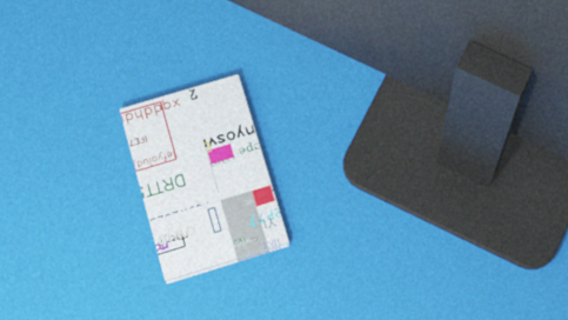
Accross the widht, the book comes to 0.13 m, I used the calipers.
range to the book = 1.56 m
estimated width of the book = 0.13 m
